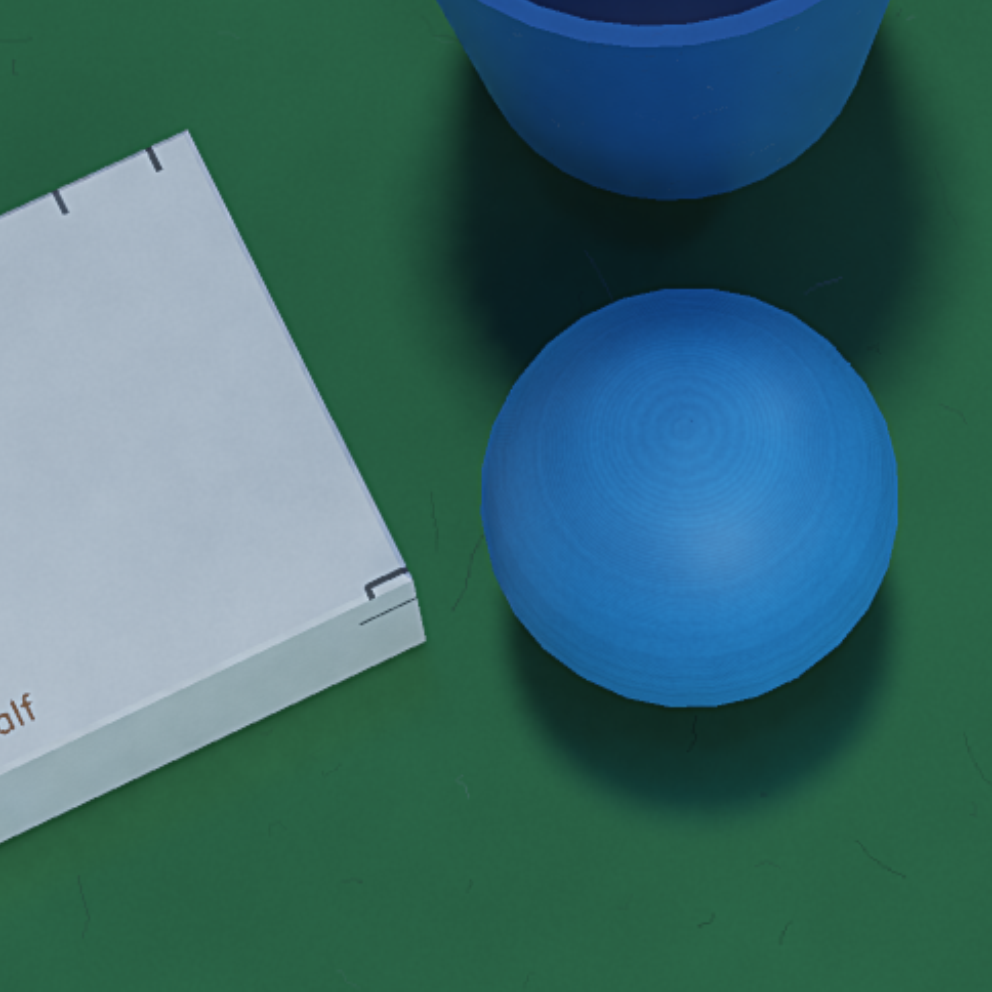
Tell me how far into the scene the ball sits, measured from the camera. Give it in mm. 842
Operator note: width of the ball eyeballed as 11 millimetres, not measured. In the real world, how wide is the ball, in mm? 55
